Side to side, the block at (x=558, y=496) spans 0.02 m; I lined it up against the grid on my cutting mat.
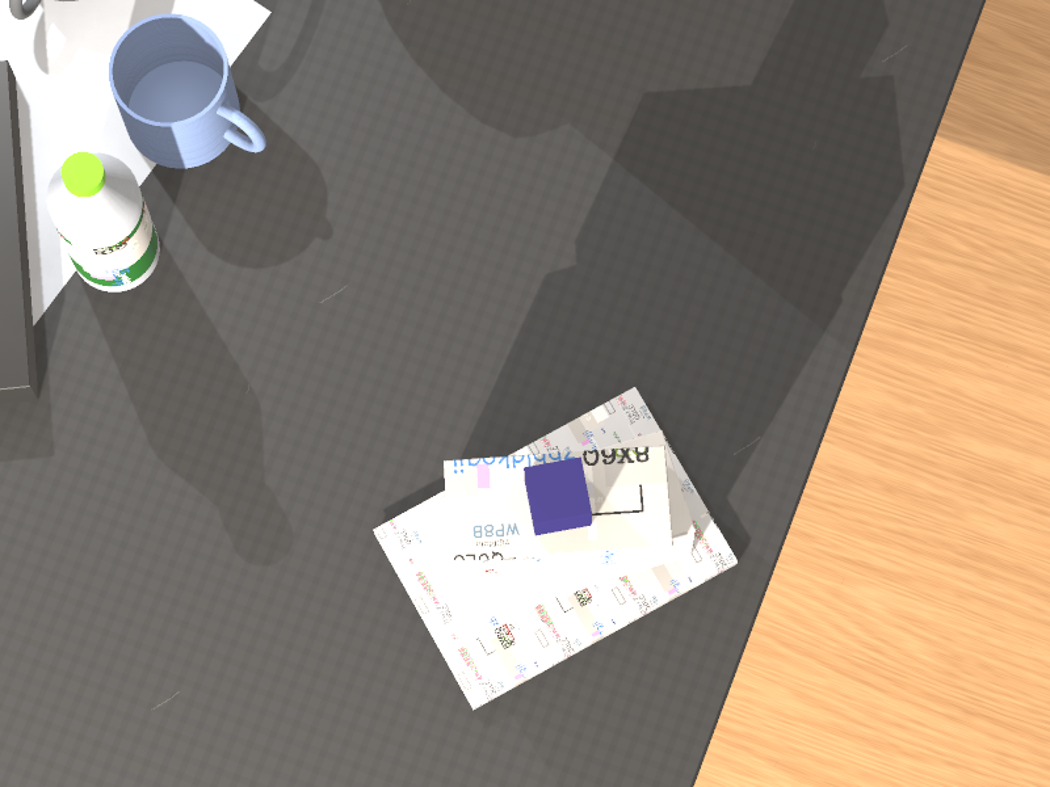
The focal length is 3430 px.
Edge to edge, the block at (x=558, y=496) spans 0.02 m.
